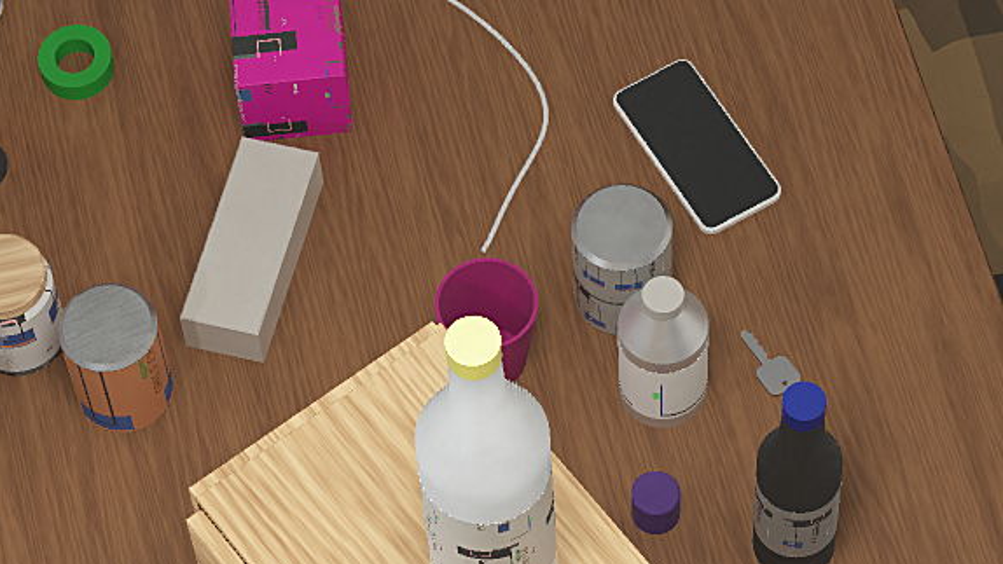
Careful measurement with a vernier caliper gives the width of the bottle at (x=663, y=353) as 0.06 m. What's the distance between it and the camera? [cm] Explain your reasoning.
True size = 6.0 cm (your figure)
Edges: (619, 351), (706, 351)
Size in pixels = 706 - 619 = 87 px
Focal length ≈ 3740 px
Distance from the camera = focal length * true size / size in pixels = 3740 * 6.0 / 87 = 257.9 cm
